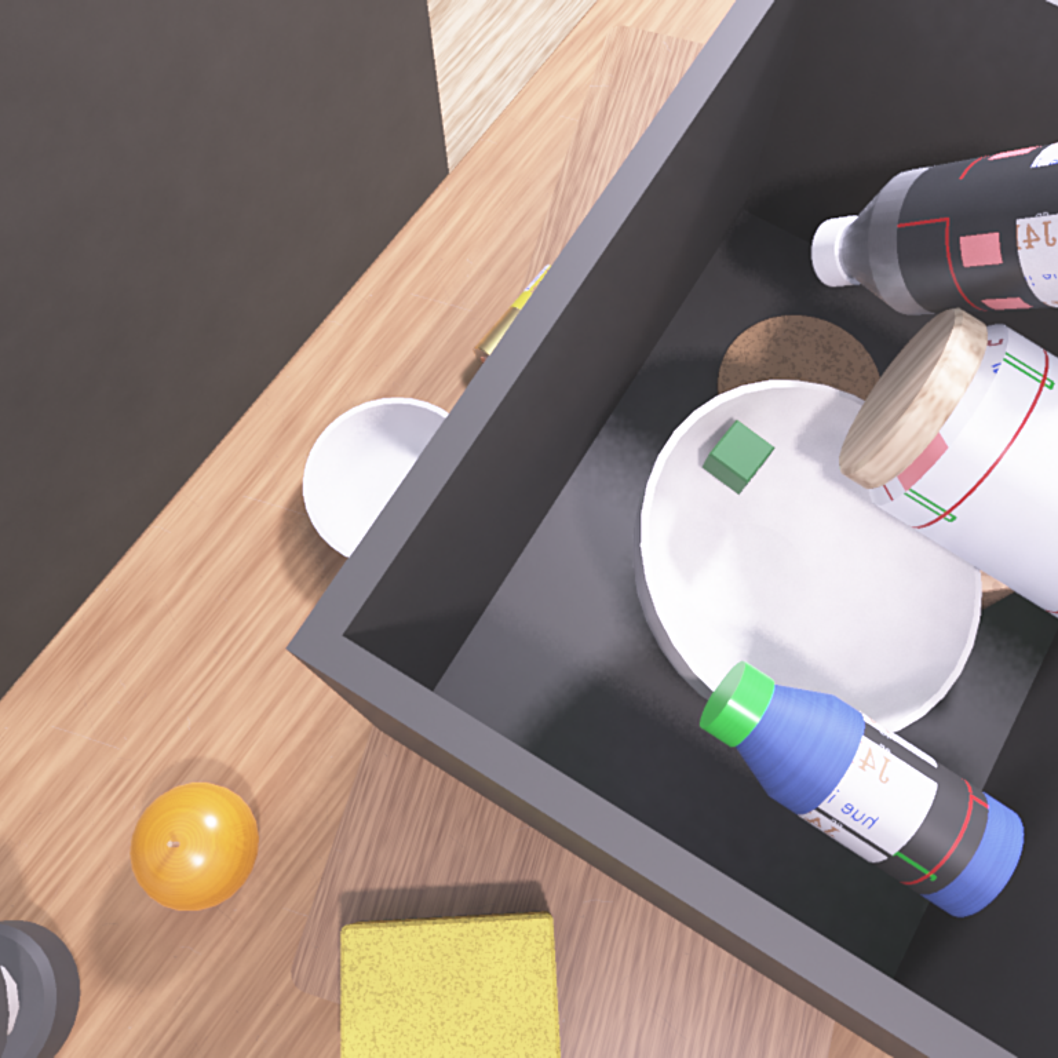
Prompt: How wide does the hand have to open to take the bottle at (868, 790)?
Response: 4.3 cm

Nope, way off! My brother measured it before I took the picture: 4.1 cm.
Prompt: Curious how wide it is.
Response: 4.1 cm

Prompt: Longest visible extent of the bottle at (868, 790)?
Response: 11.5 cm

